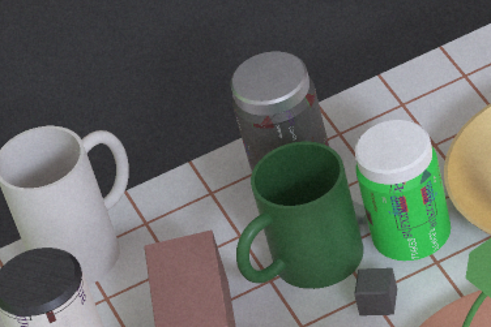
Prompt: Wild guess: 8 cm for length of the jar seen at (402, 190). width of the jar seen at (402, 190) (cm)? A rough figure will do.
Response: 6 cm

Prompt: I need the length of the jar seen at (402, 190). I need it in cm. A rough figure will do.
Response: 11 cm

